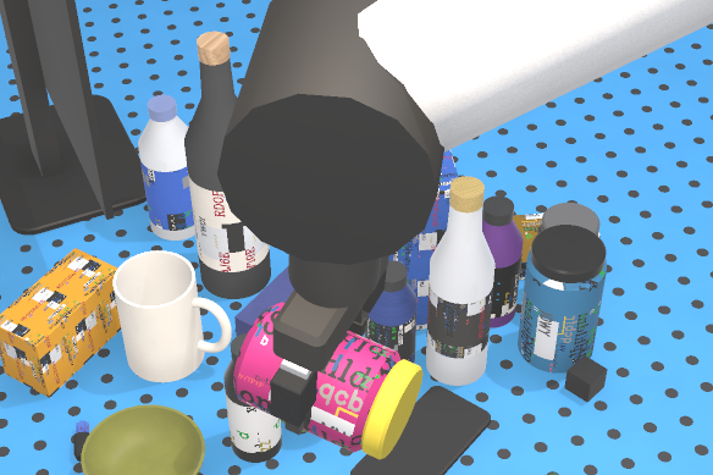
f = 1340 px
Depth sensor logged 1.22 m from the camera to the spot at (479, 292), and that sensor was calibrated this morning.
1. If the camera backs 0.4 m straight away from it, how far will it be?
It works out to 1.62 m.
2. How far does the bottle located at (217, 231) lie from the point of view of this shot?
Measured from the camera, the bottle located at (217, 231) is 1.33 m away.
